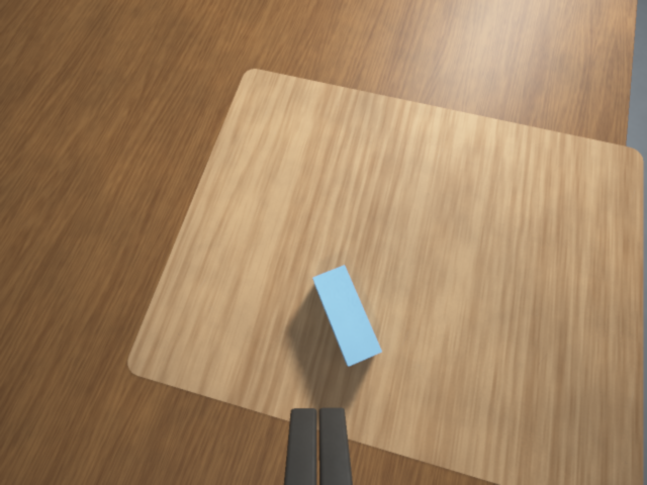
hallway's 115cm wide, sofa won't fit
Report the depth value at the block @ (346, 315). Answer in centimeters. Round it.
The depth is 25cm.

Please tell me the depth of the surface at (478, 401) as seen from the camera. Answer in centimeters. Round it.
The surface at (478, 401) sits about 26cm away.

